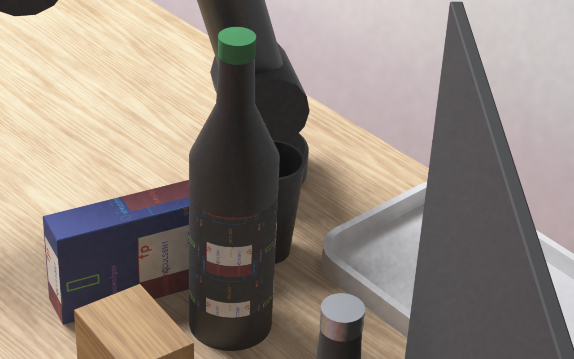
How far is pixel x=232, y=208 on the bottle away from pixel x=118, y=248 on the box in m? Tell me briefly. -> About 0.144 m.
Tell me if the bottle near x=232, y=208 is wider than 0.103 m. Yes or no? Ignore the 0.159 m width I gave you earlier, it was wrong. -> no
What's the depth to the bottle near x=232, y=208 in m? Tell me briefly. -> Approximately 1.115 m.
